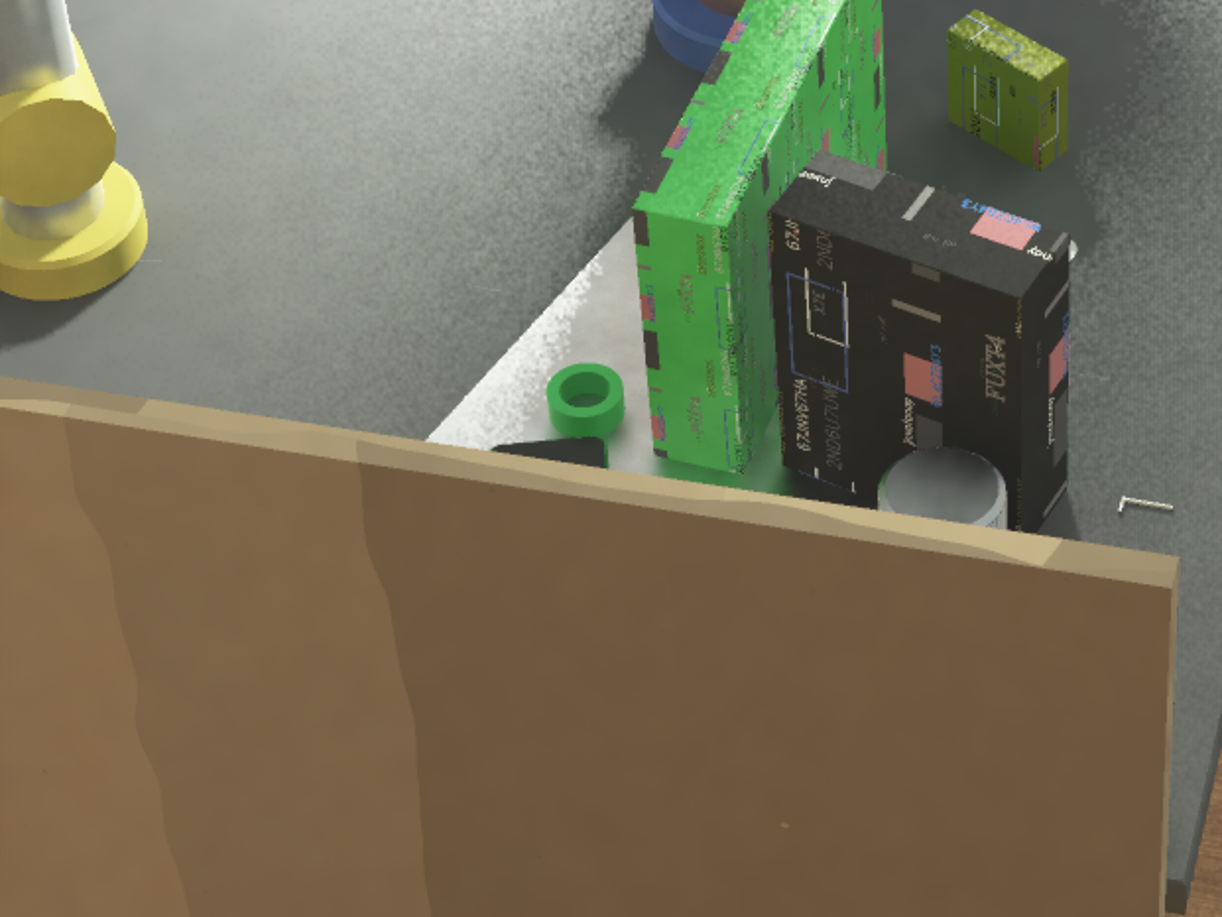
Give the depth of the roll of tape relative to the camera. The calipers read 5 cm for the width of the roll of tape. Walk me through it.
Real size = 5.0 cm, as given
Endpoints: (548, 399), (622, 399)
Size in the image = 622 - 548 = 74 px
Focal length: about 4010 px
Distance = focal length * real size / size in the image = 4010 * 5.0 / 74 = 270.9 cm
